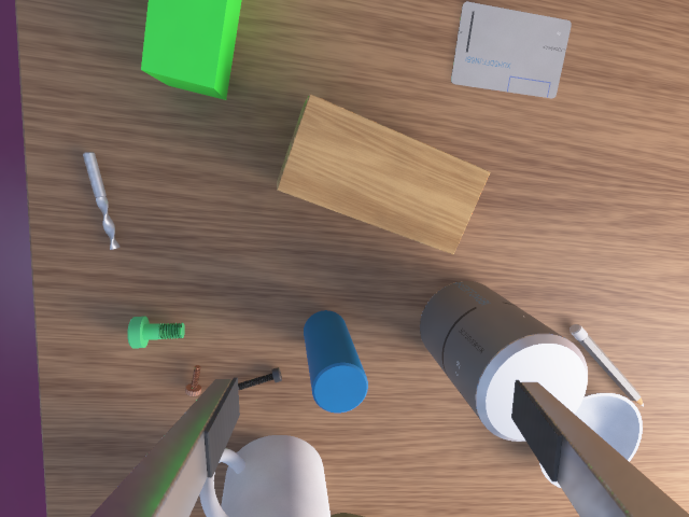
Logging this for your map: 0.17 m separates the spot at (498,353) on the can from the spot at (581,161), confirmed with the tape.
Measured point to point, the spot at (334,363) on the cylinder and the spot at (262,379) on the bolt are 0.09 m apart.
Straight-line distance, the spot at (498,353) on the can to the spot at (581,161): 0.17 m.
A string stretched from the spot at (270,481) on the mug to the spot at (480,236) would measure 0.22 m.
